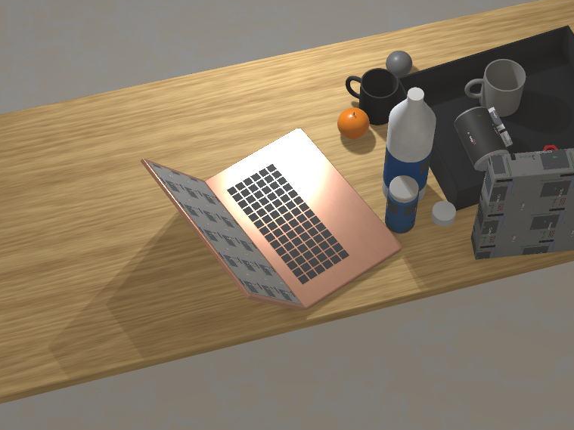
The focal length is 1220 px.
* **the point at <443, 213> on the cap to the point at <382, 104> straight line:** 0.3 metres
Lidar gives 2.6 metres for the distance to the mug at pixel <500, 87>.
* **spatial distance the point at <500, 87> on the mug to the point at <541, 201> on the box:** 0.5 metres
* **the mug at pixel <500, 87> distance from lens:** 2.6 metres
